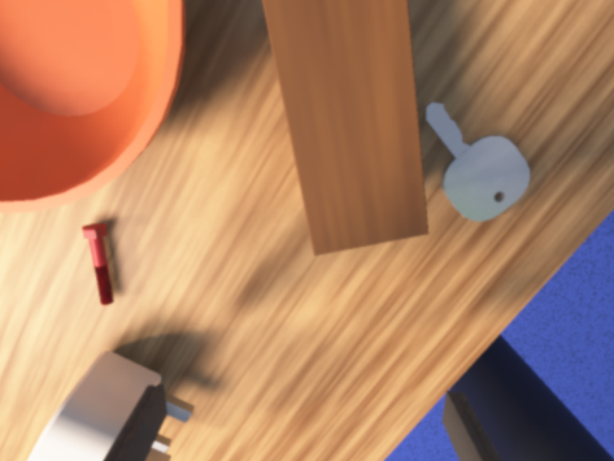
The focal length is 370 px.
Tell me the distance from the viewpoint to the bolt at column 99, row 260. Roughly 136 mm from the viewpoint.
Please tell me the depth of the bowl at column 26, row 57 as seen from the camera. Roughly 116 mm.
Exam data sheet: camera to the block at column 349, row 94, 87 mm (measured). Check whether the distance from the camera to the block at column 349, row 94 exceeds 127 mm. no
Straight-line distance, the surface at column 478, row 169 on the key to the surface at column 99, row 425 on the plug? I get 158 mm.
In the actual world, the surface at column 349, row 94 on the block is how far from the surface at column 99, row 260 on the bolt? I get 109 mm.
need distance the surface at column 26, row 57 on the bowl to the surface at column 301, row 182 It comes to 99 mm.
